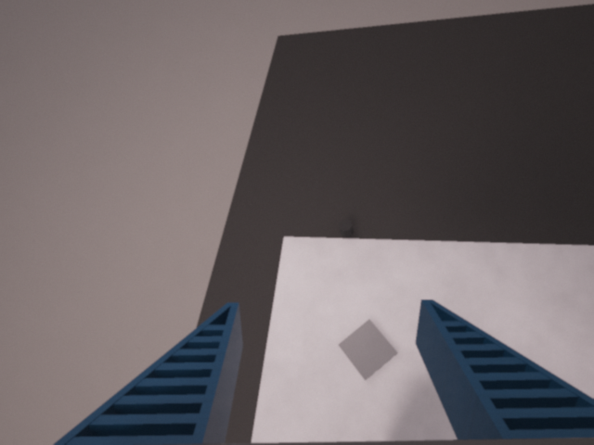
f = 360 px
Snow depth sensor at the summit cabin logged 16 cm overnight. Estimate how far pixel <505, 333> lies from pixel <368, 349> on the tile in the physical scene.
14.6 cm
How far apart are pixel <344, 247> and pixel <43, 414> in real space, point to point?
122.6 cm
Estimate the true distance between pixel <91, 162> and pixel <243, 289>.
144.5 cm
